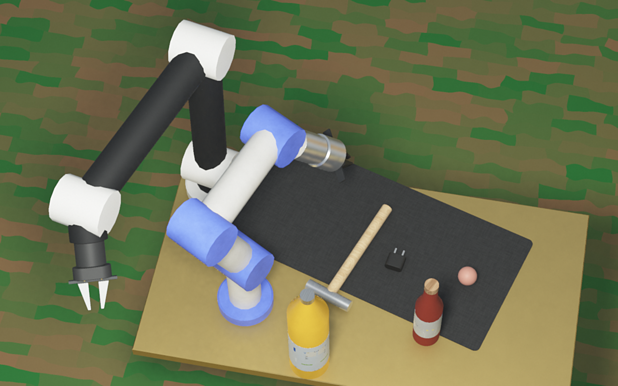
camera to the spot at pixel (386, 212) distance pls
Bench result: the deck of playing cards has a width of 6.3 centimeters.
Approximately 341 centimeters.
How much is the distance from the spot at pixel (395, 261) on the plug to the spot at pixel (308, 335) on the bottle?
approx 39 centimeters
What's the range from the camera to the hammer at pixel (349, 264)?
It's about 334 centimeters away.
